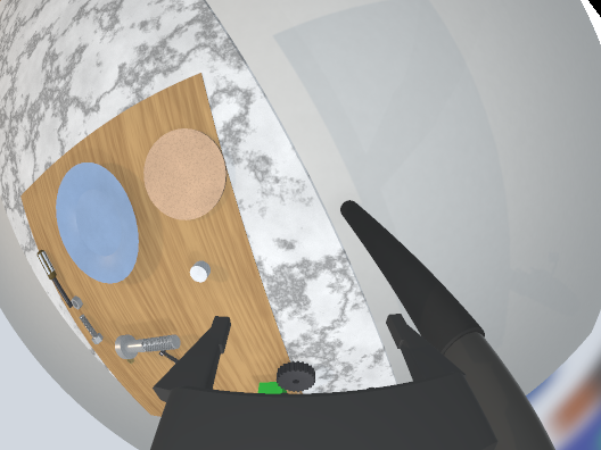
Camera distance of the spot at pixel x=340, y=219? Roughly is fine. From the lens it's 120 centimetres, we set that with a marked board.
120 centimetres
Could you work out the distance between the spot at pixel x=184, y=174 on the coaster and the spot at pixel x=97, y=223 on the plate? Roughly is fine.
15 centimetres
